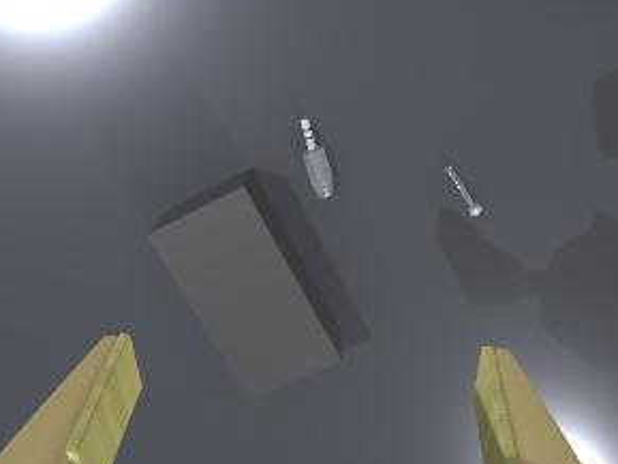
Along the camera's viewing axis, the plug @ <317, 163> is 28 cm out.
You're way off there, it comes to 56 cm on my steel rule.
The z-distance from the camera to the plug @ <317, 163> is 56 cm.
